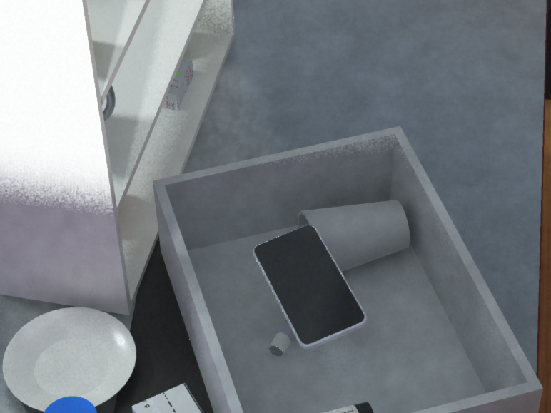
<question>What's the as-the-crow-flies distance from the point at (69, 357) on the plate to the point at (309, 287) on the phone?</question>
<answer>0.28 m</answer>
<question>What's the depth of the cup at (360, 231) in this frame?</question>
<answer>1.54 m</answer>
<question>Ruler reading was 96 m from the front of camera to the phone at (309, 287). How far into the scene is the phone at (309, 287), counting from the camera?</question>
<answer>About 1.46 m, going by the photo. Is 96 m a typo?</answer>
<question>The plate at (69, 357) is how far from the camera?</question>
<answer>1.51 m</answer>
